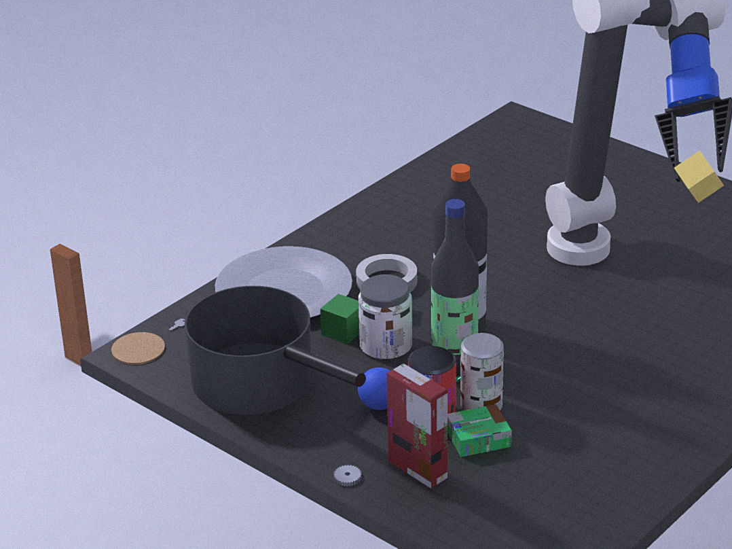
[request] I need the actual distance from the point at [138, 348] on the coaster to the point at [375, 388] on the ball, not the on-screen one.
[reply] About 0.44 m.
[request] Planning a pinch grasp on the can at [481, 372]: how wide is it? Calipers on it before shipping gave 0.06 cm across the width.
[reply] I think there's been a mix-up: it looks like 0.06 m, not 0.06 cm.
